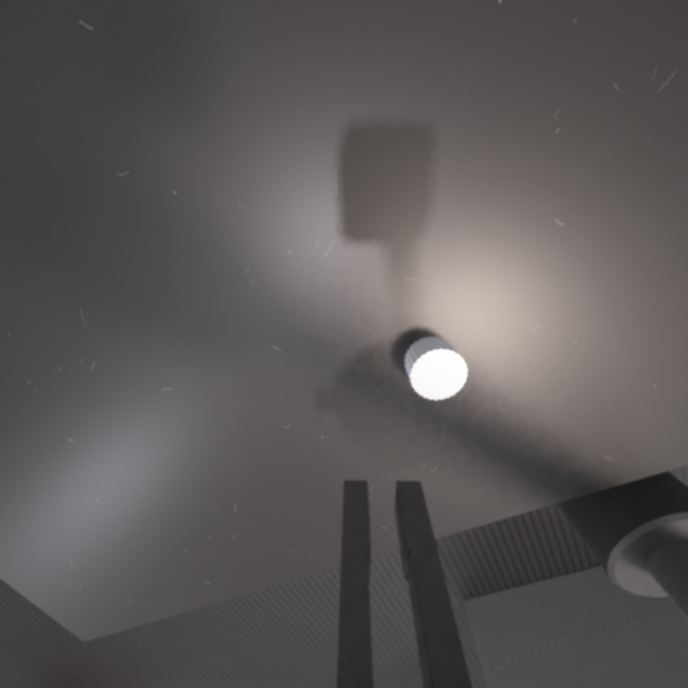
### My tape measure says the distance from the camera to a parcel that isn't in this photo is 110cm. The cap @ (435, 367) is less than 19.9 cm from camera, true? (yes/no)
yes

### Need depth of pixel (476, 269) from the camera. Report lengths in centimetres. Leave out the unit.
17.3

